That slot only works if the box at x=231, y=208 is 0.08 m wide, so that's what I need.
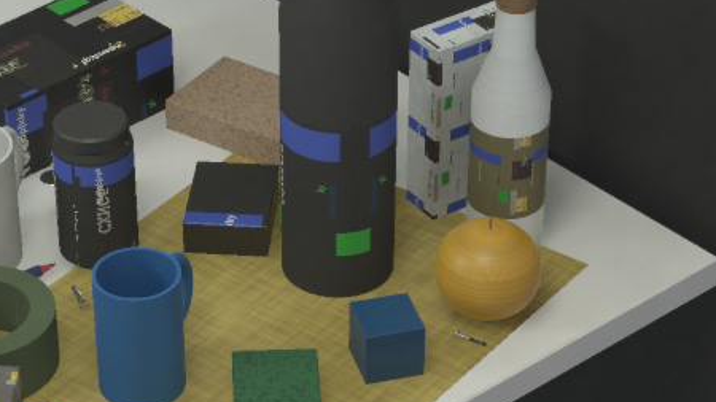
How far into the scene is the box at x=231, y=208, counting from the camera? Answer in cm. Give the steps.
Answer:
Physical size ~ 7.1 cm
Edge pixels: (187, 206), (276, 211)
Size in the image = sqrt((276 - 187)**2 + (211 - 206)**2) = 89 px
Focal length ~ 2440 px
Distance from the camera = focal length * physical size / size in the image = 2440 * 7.1 / 89 = 194.7 cm
